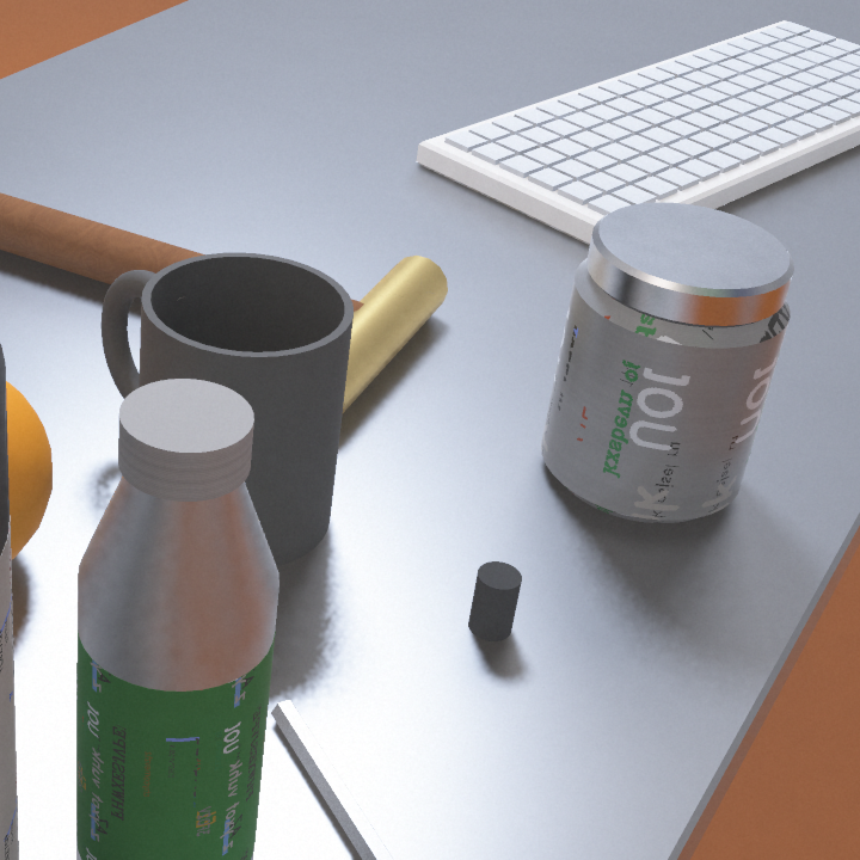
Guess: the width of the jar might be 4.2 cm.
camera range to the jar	54 cm.
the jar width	7.4 cm.
